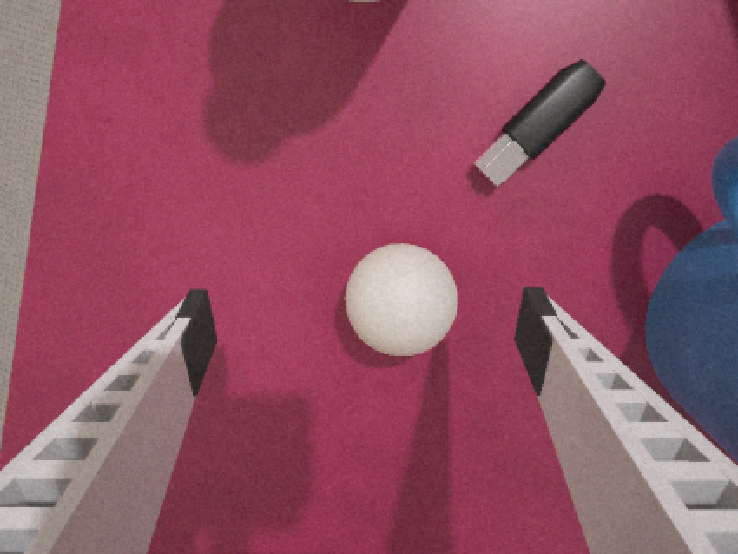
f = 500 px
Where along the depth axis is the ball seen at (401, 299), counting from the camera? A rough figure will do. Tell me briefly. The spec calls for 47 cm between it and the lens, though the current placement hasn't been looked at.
16 cm, roughly.
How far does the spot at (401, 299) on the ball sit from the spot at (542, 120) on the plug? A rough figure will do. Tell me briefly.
I get 8 cm.
